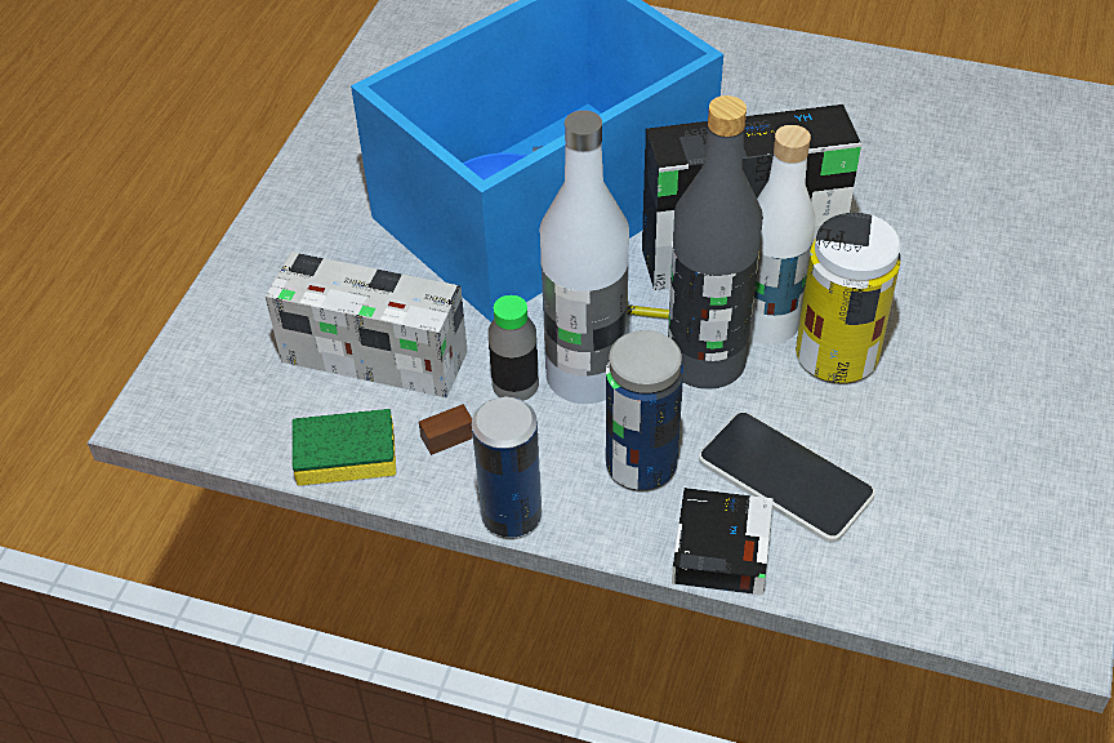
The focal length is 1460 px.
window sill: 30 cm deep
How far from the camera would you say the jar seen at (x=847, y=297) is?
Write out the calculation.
Real span ≈ 7.7 cm
Opposite edges: (805, 287), (890, 306)
Apparent span = √((890 − 805)² + (306 − 287)²) = 87 px
Depth = focal length × real span ÷ apparent span = 1460 × 7.7 ÷ 87 = 129.2 cm
